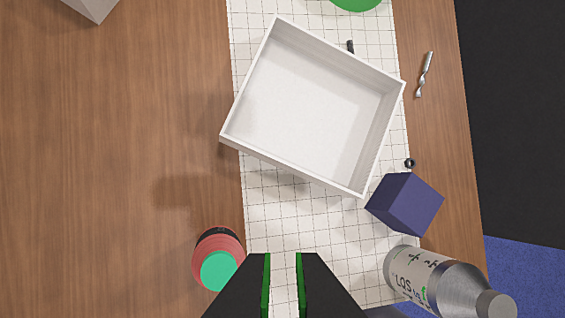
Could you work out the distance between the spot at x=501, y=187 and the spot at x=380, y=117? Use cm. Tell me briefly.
Estimated: 50cm.

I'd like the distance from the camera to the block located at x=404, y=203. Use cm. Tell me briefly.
Around 34.7cm.

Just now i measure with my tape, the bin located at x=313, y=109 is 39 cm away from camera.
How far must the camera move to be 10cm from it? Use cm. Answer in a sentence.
Going by the figure you gave, it's 29cm.

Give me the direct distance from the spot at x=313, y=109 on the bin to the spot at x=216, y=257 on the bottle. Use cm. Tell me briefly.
Straight line: 21.8cm.

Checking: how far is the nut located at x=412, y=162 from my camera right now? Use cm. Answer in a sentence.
The camera is 41.3cm from the nut located at x=412, y=162.

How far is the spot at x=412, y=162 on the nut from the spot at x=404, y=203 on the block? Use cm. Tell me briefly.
Straight line: 8.9cm.

